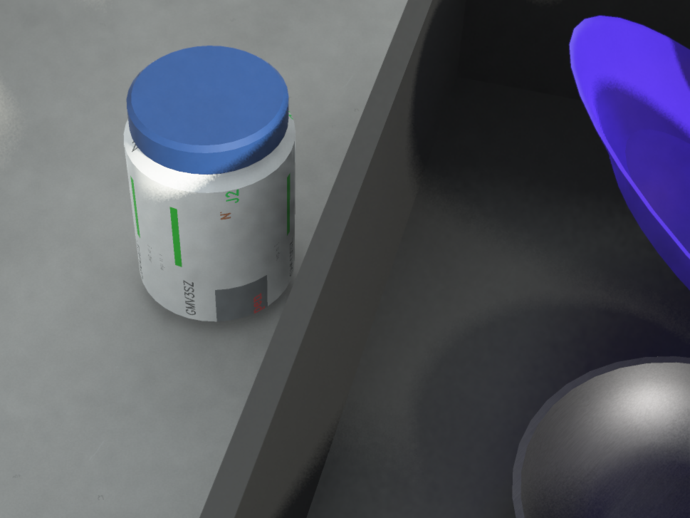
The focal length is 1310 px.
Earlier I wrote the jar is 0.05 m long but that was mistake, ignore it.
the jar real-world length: 0.114 m
